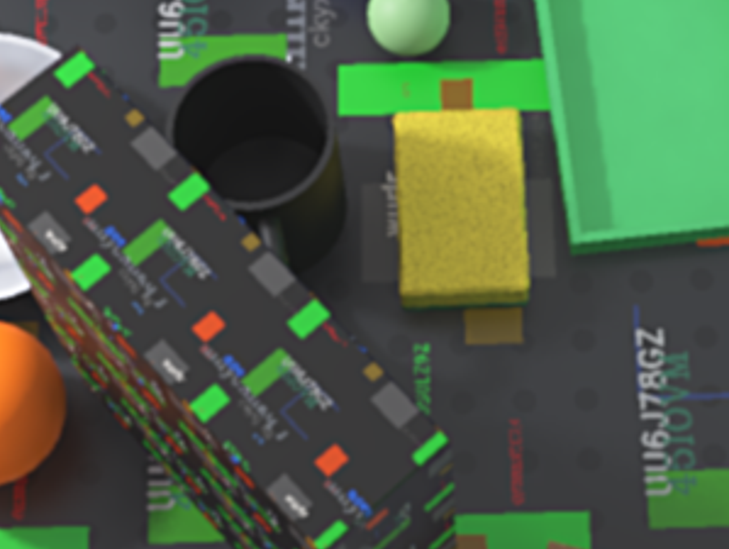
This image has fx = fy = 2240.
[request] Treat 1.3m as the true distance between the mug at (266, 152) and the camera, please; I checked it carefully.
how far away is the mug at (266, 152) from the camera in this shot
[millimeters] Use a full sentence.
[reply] The distance from the camera to the mug at (266, 152) is 1300 mm.
